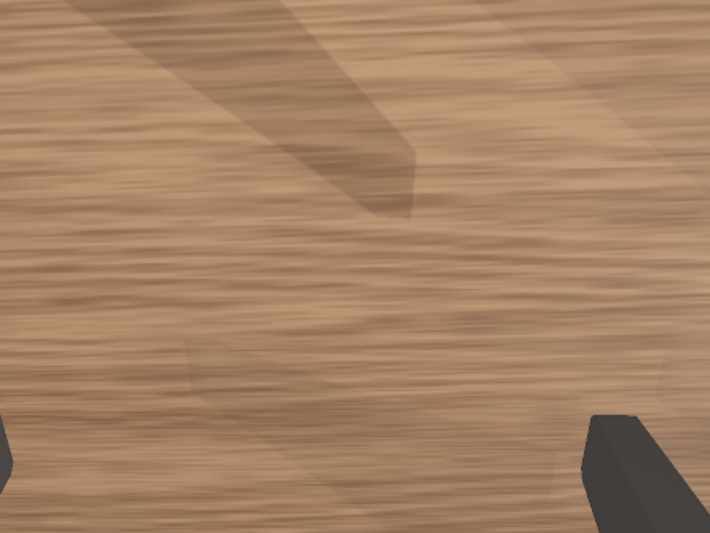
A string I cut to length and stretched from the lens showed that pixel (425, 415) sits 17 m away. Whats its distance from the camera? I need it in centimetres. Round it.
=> It looks closer to 17 cm, so I'd double-check that 17 m.
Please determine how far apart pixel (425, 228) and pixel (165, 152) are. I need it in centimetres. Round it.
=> approximately 5 cm
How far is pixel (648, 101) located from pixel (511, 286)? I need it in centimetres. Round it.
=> approximately 5 cm
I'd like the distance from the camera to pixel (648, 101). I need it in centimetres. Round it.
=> approximately 13 cm
